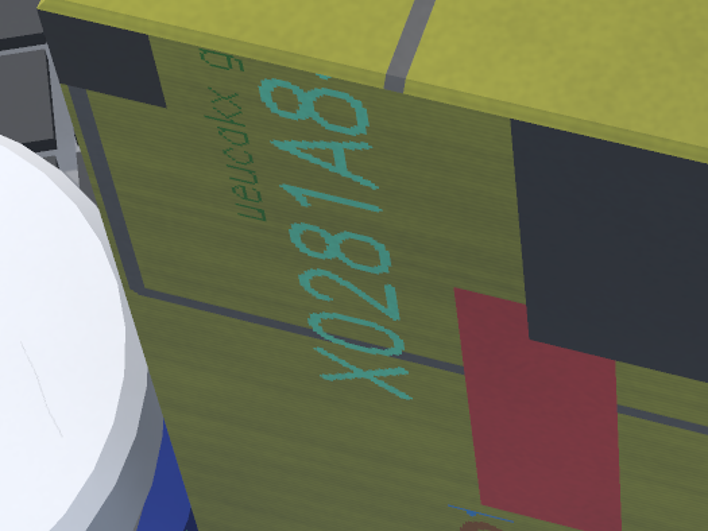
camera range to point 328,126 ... 9 inches.
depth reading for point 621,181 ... 9 inches.
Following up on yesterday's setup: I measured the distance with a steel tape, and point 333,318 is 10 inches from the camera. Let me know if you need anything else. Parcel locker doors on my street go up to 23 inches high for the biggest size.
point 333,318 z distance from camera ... 10 inches.
